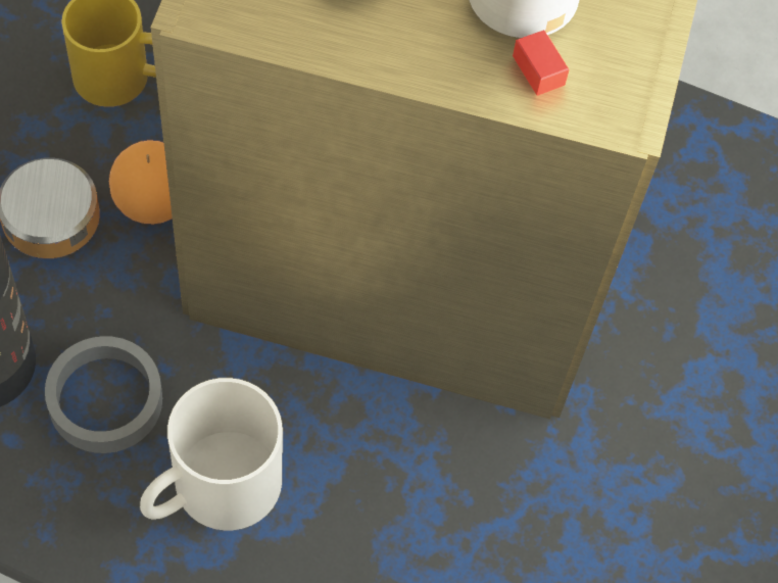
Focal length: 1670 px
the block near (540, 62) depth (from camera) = 102 cm
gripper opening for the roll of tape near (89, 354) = 9.2 cm
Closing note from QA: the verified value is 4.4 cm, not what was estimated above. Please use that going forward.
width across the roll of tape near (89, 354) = 4.4 cm
